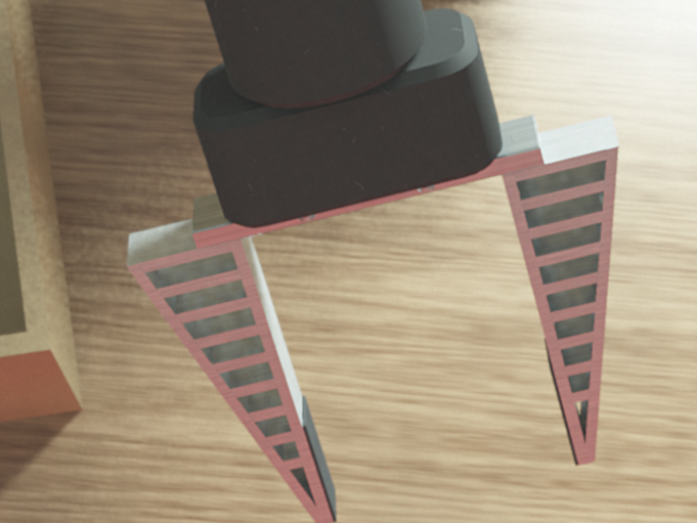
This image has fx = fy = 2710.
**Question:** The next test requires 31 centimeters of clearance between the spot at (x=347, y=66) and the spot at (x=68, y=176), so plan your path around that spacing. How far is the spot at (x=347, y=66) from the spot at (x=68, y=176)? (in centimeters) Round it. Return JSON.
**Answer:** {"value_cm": 42}

